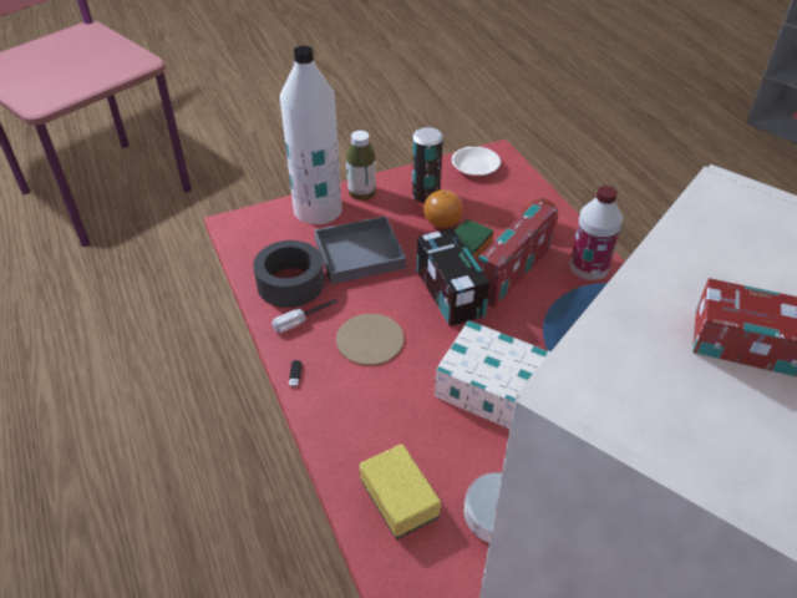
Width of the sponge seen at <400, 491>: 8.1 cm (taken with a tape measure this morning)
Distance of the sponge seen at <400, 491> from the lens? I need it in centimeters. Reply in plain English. Depth: 106.9 centimetres.
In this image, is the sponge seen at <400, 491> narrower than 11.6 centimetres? yes
